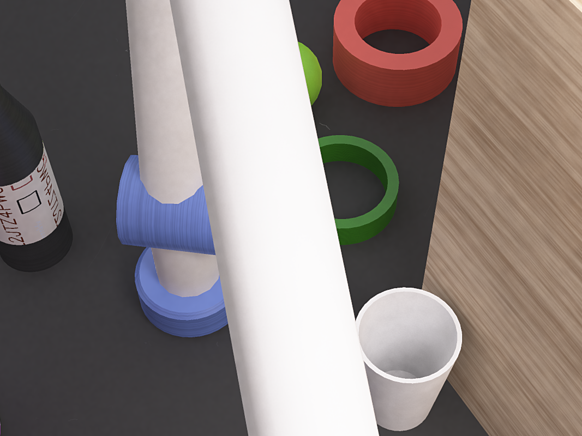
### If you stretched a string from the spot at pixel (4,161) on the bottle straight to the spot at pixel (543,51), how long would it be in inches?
About 15.7 inches

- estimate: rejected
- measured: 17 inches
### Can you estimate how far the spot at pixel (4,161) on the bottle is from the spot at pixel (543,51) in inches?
17 inches

